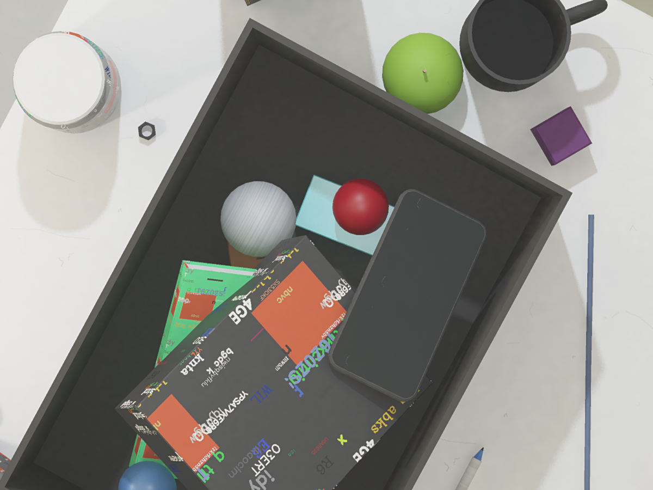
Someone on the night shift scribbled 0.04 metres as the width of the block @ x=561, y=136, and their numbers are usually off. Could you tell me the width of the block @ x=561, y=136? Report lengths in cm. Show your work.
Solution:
Depth ≈ 180.1 cm
Opposite edges: (540, 148), (581, 124)
Size in the image = sqrt((581 - 540)^2 + (148 - 124)^2) = 48 px
Focal length ≈ 2350 px
Physical size = depth * size in the image / focal length = 180.1 * 48 / 2350 = 3.7 cm
